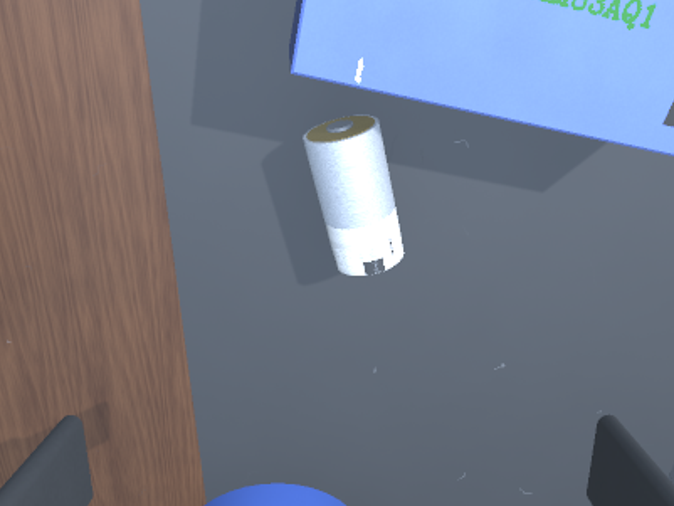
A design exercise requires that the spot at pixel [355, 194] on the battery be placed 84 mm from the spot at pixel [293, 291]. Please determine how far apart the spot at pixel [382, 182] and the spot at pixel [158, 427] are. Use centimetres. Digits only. 15.7
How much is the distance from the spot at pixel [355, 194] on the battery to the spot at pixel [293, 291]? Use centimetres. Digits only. 6.1
